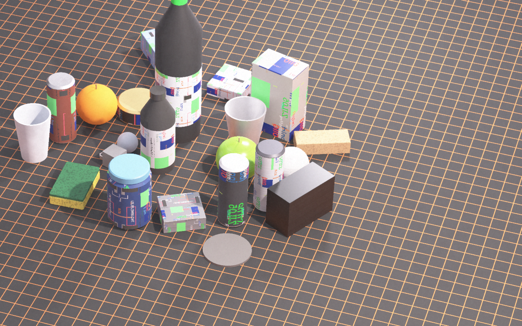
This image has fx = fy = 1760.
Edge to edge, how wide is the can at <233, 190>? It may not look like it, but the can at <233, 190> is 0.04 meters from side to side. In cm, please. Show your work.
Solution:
Actual span = 4.0 cm (your figure)
Answer: 4.0 cm
